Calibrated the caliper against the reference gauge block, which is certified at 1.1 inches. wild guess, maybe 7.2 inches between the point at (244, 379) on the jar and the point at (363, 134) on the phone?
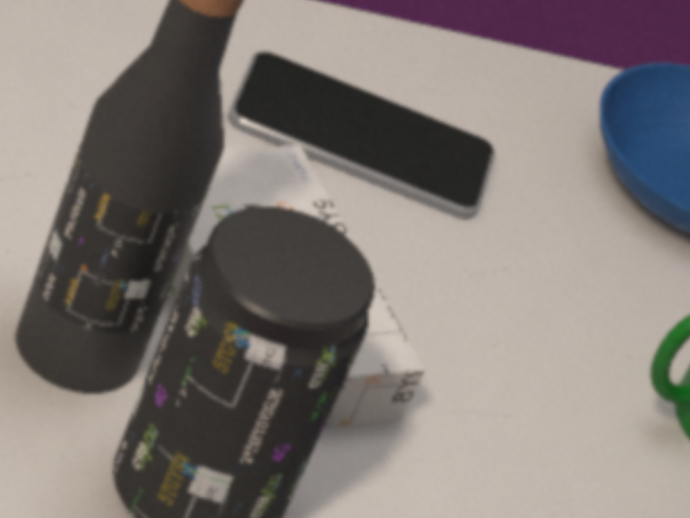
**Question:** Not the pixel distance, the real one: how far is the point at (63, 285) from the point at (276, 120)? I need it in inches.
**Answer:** I'd say 9.8 inches.

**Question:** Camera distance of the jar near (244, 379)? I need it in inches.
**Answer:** About 45.5 inches.

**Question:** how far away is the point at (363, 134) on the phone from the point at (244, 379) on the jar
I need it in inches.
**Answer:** Approximately 13.6 inches.

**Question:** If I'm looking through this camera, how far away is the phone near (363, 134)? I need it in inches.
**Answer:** 58.2 inches.

